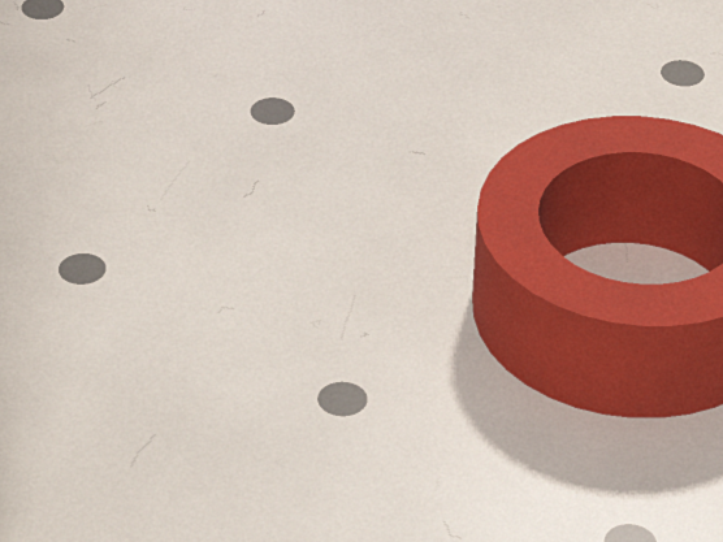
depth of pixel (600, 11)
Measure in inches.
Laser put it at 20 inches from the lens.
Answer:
20
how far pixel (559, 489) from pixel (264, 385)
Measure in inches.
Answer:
1.9
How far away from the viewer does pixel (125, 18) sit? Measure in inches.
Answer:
19.8
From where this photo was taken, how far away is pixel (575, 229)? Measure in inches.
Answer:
17.9
